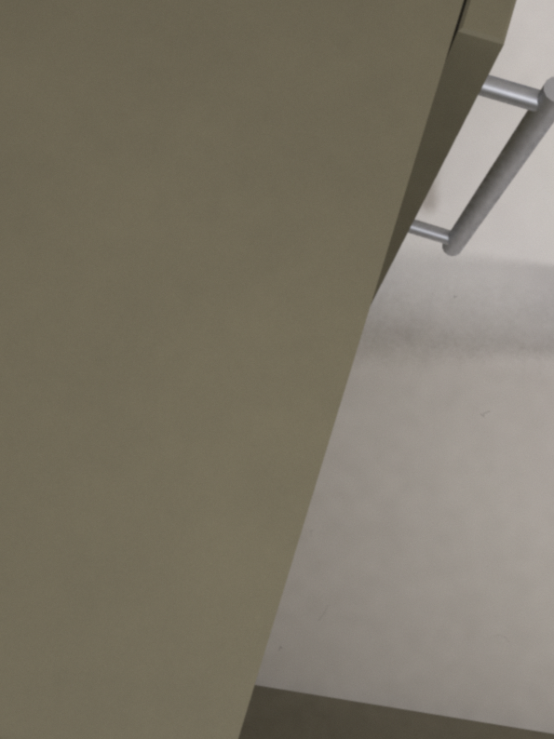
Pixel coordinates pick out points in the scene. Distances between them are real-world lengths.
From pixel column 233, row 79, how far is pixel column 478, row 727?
about 34.3cm

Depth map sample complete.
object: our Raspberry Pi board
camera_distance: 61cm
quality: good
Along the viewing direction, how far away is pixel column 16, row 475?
about 20.4cm

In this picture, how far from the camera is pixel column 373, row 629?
about 45.3cm

